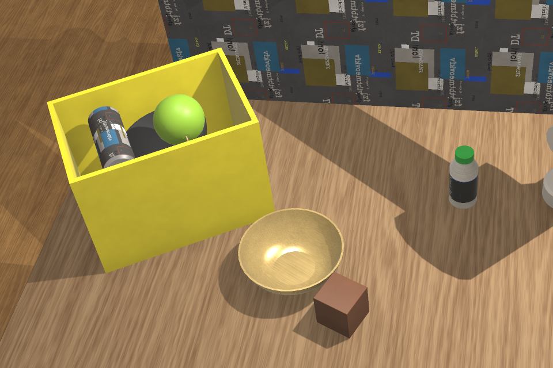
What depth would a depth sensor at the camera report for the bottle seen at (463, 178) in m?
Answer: 1.55 metres.
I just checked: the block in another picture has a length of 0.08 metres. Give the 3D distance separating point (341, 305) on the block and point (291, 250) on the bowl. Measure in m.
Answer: 0.19 metres.
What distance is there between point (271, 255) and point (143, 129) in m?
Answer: 0.3 metres.
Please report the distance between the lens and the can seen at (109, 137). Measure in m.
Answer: 1.52 metres.
